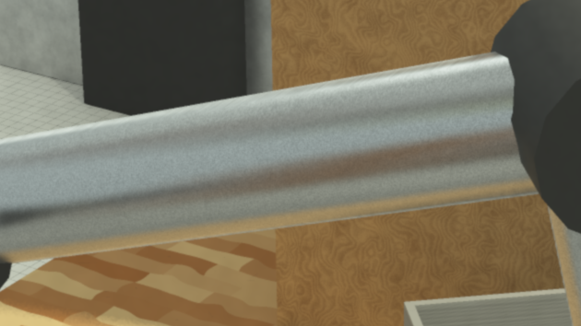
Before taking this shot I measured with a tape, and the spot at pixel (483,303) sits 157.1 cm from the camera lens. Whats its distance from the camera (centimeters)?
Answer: 157.1 cm
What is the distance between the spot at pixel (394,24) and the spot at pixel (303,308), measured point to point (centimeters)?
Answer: 26.6 cm
